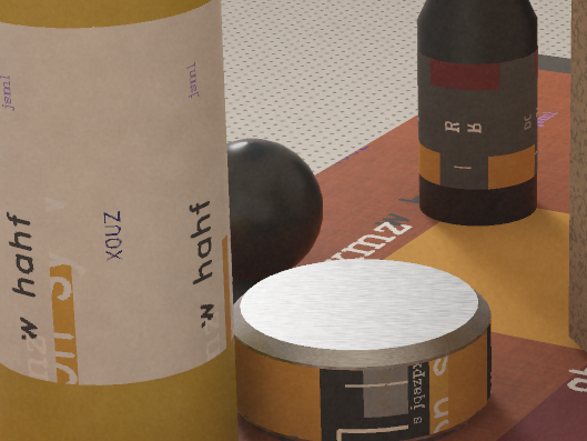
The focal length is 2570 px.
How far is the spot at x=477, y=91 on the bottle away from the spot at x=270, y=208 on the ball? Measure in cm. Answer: 10.6
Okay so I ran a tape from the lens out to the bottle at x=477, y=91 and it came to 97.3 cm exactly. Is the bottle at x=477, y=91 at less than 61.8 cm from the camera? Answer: Nope.
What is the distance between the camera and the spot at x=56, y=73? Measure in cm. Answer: 73.1
